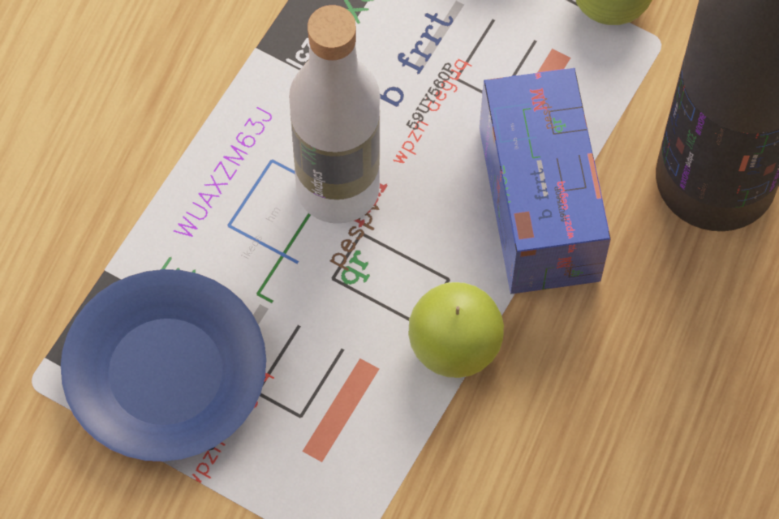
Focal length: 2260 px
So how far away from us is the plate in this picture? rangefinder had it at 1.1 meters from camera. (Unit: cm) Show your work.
Depth = 110.0 cm (as stated)
So the depth is 110.0 cm.
